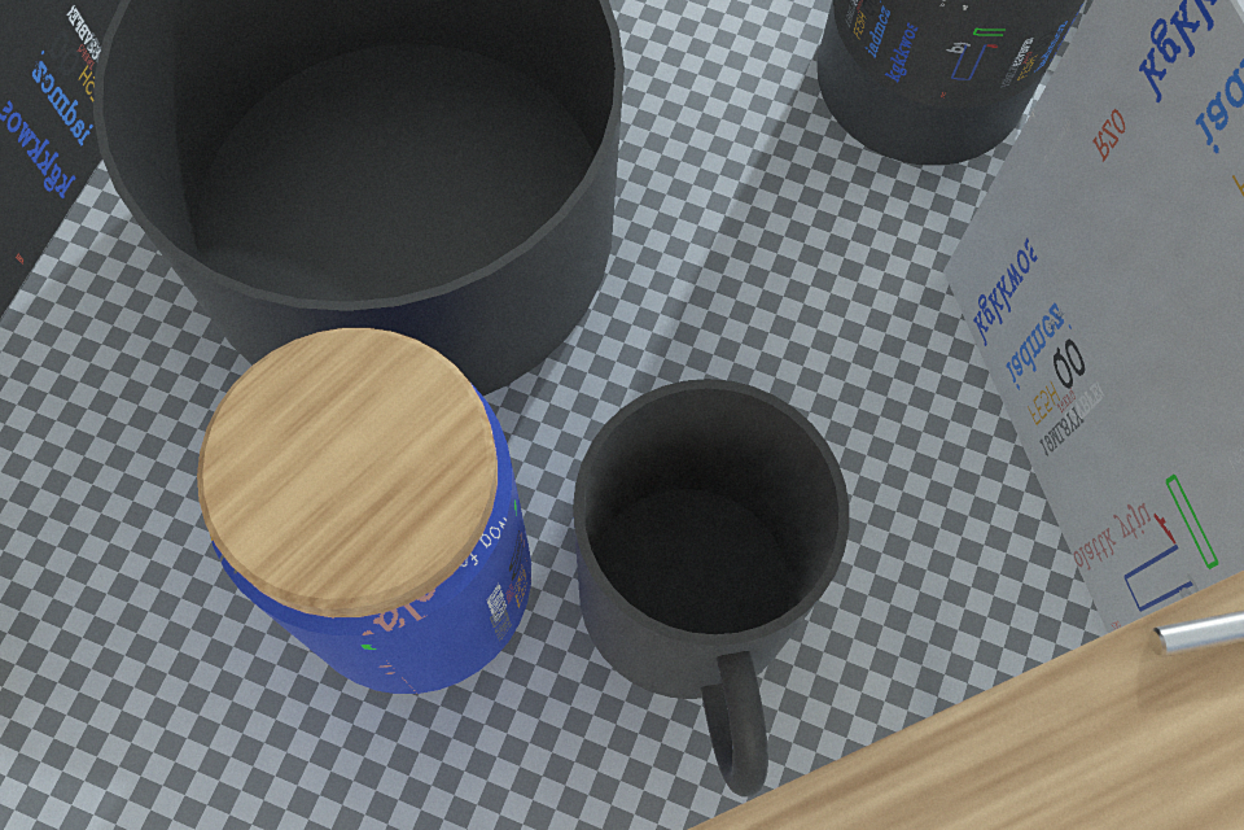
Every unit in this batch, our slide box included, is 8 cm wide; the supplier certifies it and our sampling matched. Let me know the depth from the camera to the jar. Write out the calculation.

Real size ≈ 7.9 cm
Opposite edges: (280, 623), (473, 387)
Size in pixels = √((473 - 280)² + (623 - 387)²) = 305 px
Focal length ≈ 1260 px
Depth = focal length × real size / size in pixels = 1260 × 7.9 / 305 = 32.6 cm
